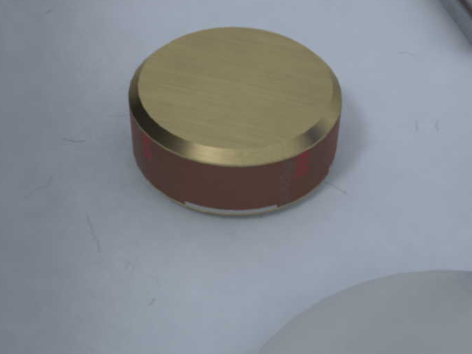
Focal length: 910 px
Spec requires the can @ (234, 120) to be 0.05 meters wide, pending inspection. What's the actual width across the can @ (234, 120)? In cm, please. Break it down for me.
Depth ≈ 35.2 cm
Opposite edges: (131, 121), (339, 121)
Size in pixels = 339 - 131 = 208 px
True size = depth × size in pixels / focal length = 35.2 × 208 / 910 = 8.0 cm
